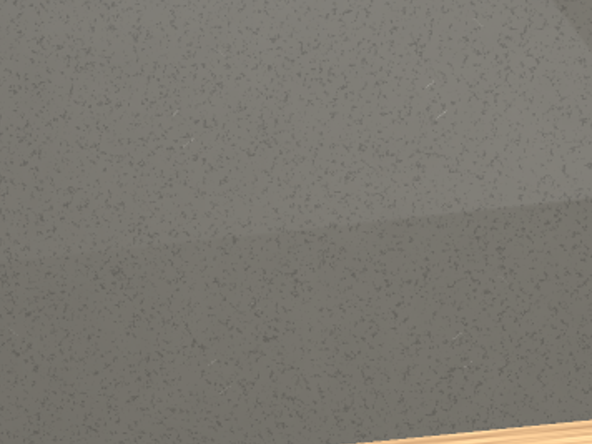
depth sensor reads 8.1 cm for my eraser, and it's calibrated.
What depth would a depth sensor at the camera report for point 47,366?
Point 47,366 sits about 124.9 cm away.

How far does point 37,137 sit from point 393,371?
roughly 55.3 cm

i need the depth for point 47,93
That's 121.6 cm.

